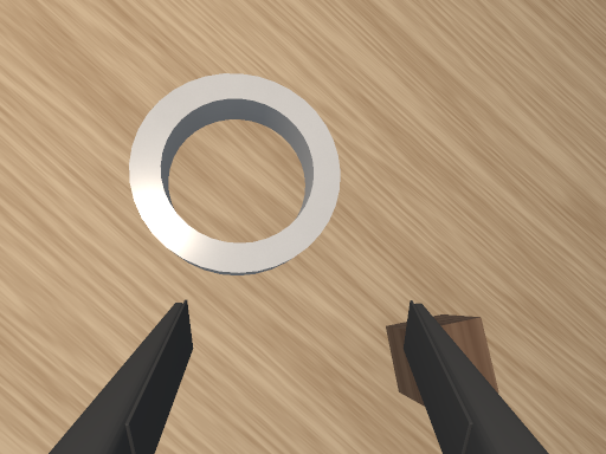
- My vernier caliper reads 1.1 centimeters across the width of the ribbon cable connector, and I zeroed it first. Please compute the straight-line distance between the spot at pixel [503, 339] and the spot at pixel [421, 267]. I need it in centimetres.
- 6.5 centimeters
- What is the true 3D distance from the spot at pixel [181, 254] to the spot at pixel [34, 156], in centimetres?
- 9.8 centimeters
